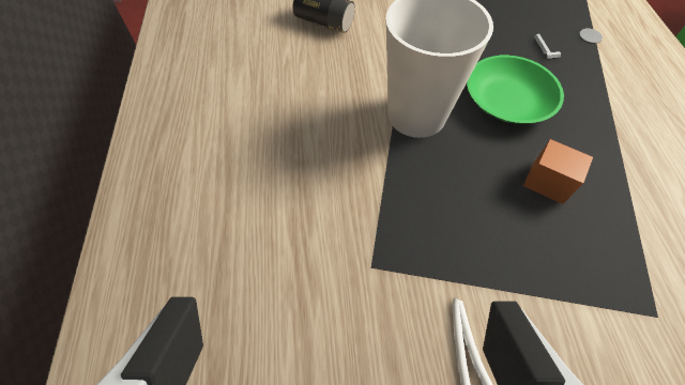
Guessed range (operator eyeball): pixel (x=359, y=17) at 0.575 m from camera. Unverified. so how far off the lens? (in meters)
0.462 m.
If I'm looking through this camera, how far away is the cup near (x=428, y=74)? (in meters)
0.292 m.
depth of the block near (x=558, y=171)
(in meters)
0.309 m.
